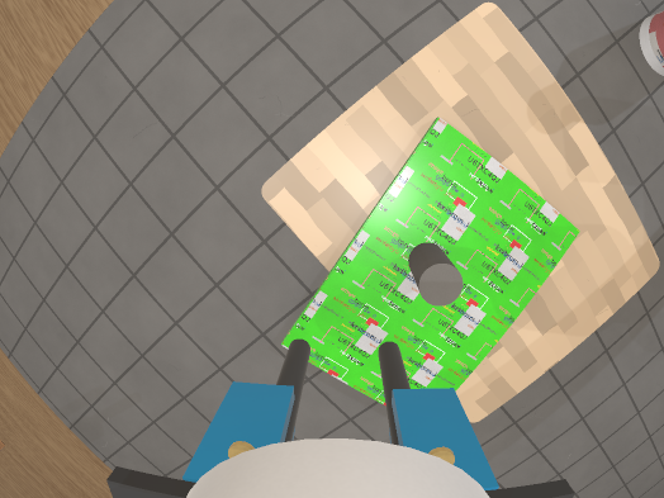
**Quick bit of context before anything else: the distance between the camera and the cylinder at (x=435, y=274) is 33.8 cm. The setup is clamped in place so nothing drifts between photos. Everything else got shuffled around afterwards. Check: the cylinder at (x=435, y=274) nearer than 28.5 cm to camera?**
No.

